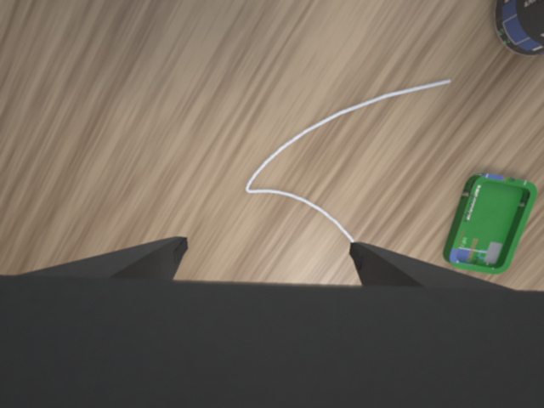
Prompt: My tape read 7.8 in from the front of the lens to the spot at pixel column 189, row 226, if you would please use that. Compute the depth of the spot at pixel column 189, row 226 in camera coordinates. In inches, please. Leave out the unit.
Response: 7.8

